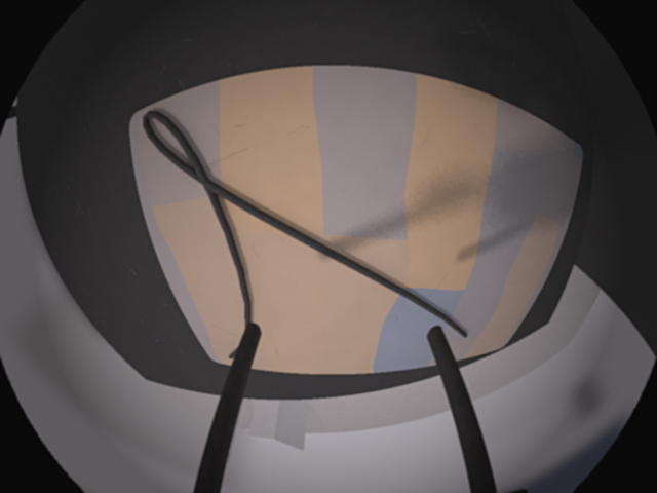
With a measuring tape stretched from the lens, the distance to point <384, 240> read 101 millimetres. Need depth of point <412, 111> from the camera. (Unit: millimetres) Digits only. 72
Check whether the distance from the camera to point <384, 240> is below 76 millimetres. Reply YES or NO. NO
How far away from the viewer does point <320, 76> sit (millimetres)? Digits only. 67
